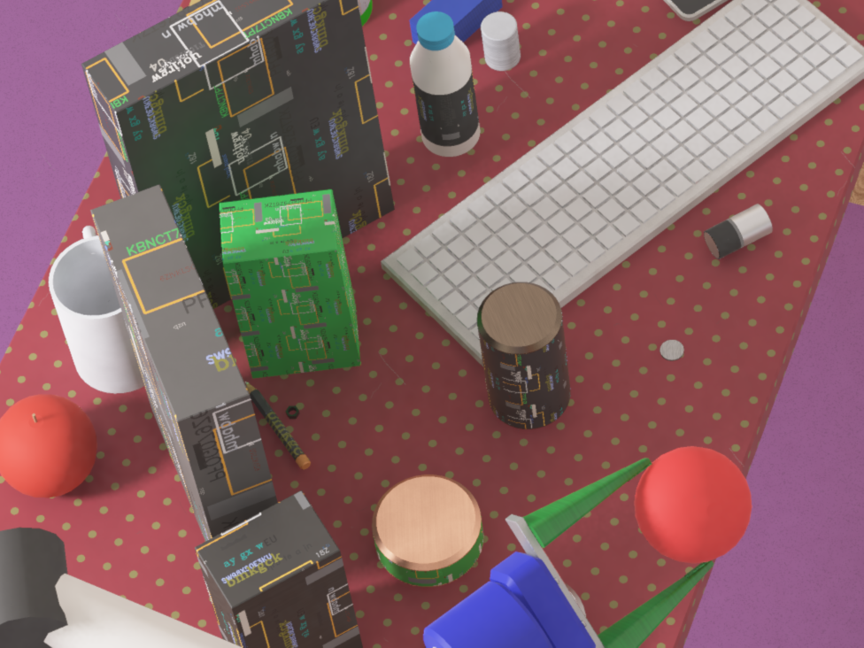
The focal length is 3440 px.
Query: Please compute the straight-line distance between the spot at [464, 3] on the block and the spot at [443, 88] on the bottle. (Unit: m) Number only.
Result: 0.15
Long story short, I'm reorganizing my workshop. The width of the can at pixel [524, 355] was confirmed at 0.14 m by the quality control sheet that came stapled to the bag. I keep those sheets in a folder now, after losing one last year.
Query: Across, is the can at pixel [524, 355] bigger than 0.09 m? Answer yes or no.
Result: Yes.
